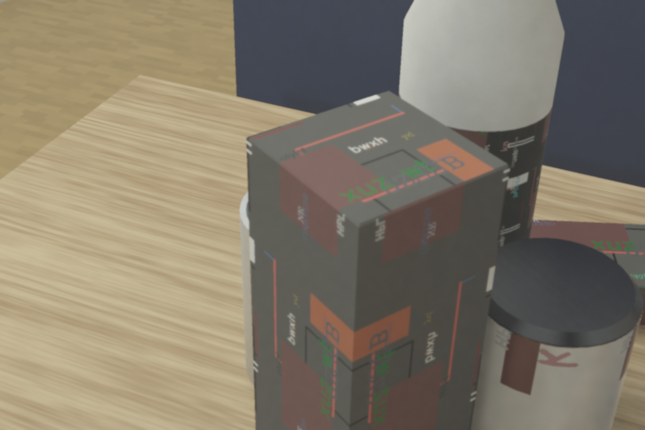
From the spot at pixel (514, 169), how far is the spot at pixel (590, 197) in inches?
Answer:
Around 9.2 inches.
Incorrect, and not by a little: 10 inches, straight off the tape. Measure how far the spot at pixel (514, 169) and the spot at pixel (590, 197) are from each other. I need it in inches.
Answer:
10 inches.
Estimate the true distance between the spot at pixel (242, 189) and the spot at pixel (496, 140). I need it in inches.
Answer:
Around 11.4 inches.
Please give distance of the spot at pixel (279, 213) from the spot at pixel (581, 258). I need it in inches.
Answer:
Around 6.5 inches.
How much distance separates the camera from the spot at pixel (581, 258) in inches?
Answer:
Around 18.6 inches.
